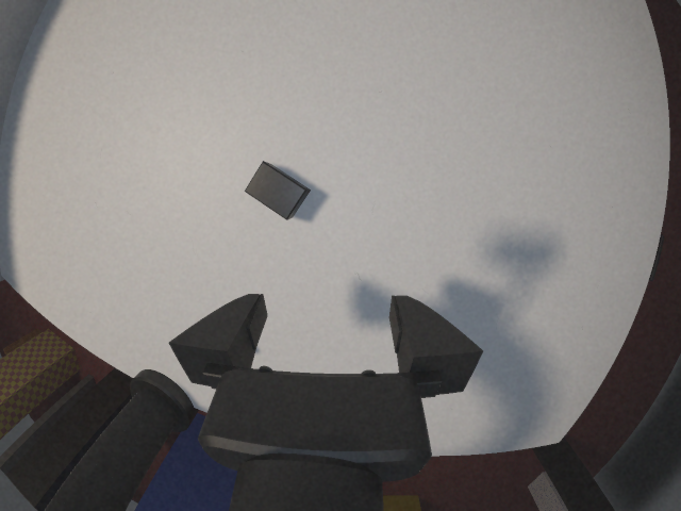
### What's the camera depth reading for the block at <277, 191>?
17.6 centimetres

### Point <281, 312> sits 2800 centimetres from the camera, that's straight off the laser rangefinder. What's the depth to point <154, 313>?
22.6 centimetres

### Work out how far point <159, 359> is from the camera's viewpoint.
23.9 centimetres

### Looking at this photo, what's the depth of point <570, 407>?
25.4 centimetres

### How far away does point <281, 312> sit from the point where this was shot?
It looks closer to 22 centimetres, so I'd double-check that 2800 centimetres.

